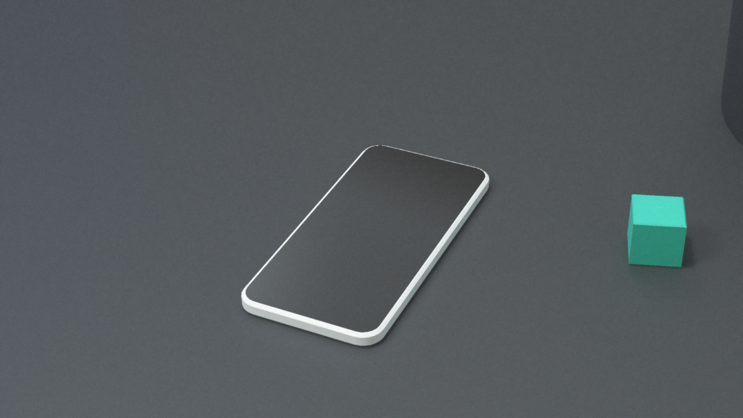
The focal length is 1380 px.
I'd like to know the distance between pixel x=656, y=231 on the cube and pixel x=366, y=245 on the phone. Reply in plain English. A straight line from pixel x=656, y=231 on the cube to pixel x=366, y=245 on the phone would be 14.8cm long.
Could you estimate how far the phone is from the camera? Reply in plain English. The camera is separated from the phone by 71.4cm.
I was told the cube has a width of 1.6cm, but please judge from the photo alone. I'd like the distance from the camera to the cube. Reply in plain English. The camera depth at the cube is 69.6cm.
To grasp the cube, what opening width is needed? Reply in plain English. The cube has a width of 2.9cm.
